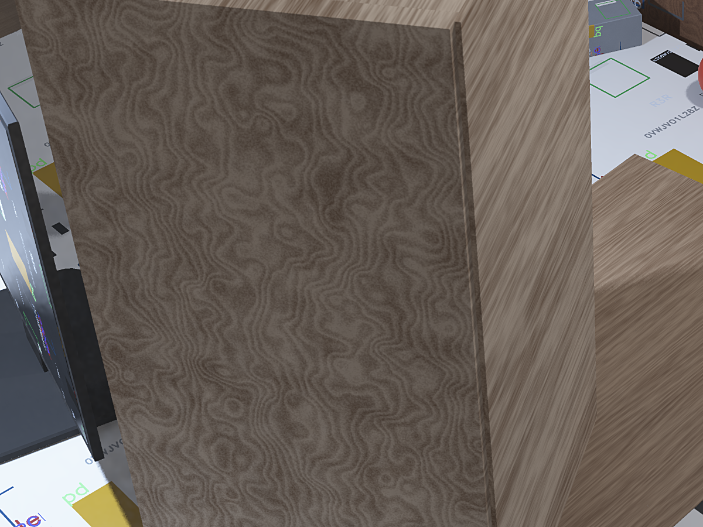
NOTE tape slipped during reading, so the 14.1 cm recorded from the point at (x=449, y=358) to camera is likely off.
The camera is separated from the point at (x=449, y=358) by 112.6 cm.
